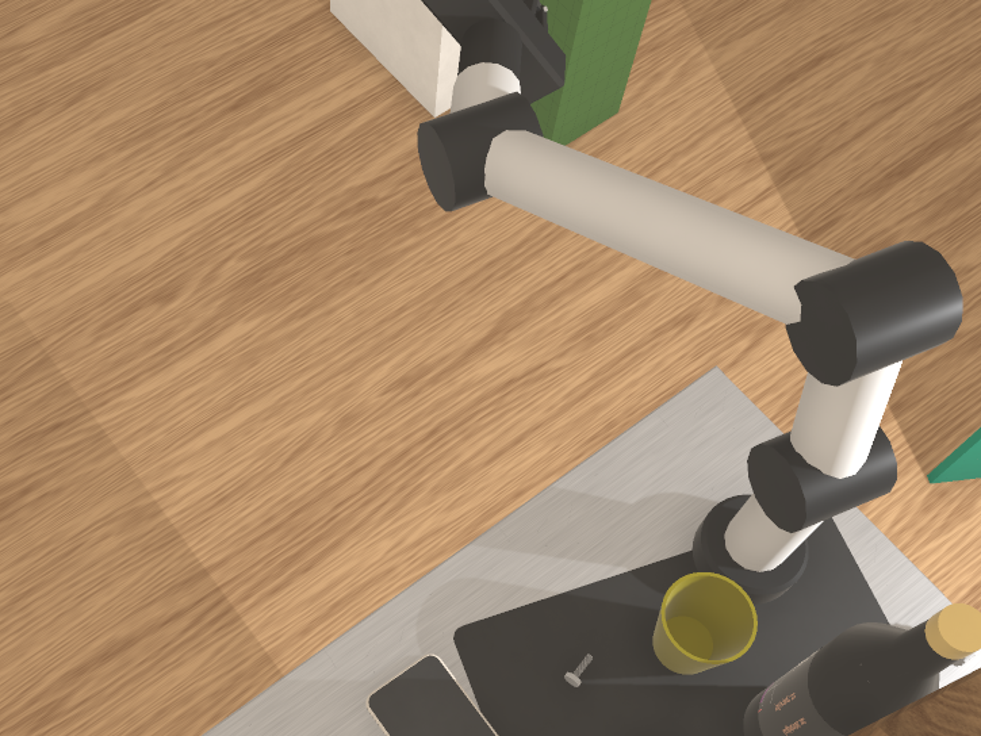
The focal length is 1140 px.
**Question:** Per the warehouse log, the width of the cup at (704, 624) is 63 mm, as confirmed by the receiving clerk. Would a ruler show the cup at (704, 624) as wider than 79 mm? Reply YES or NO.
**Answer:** NO

